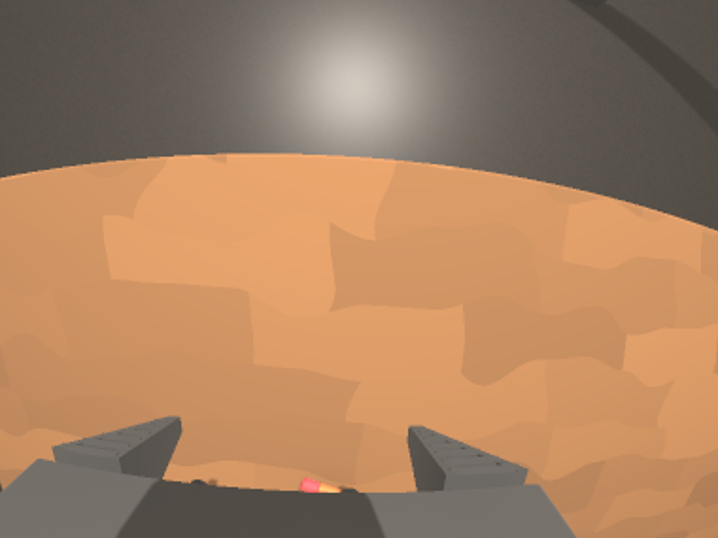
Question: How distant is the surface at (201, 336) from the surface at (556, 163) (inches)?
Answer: 49.9 inches

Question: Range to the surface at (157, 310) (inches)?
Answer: 9 inches

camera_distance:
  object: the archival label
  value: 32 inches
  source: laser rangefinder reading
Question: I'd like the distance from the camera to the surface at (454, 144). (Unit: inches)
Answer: 45.6 inches

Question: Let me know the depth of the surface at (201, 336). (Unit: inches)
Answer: 9.2 inches

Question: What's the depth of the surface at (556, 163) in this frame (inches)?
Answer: 46.8 inches

